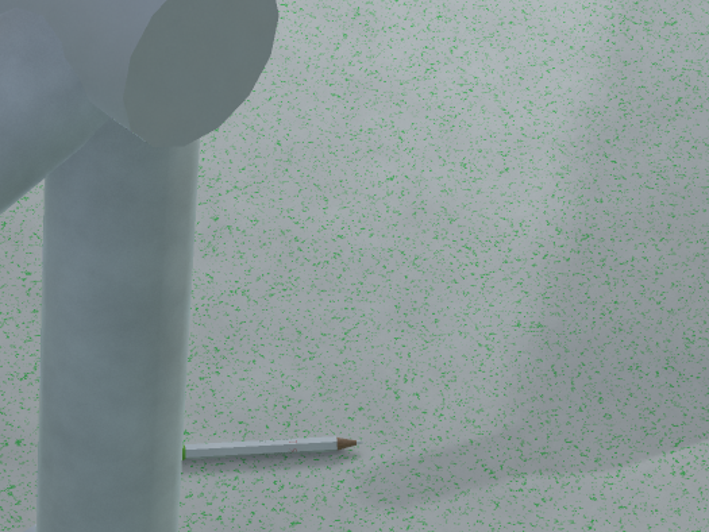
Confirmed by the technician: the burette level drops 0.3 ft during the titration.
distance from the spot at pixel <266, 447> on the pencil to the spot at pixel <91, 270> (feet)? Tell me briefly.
Looks like 1.7 ft.

